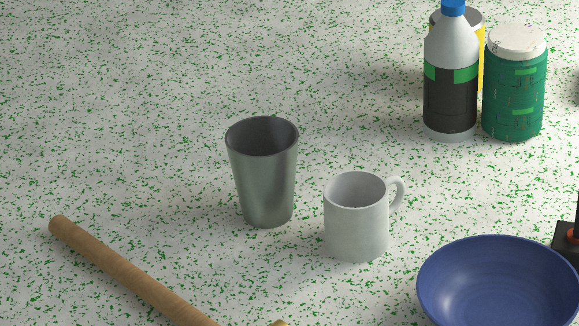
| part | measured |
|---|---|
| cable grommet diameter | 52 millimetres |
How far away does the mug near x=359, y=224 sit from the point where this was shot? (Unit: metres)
Around 1.37 m

